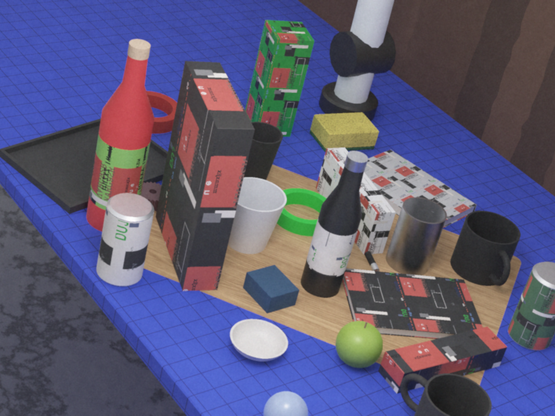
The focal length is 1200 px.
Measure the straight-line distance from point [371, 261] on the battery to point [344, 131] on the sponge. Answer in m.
0.34
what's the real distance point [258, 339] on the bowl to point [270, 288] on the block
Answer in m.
0.09
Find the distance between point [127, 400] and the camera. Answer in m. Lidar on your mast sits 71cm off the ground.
2.64
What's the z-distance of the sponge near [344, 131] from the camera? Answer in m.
2.13
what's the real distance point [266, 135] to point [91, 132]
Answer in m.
0.3
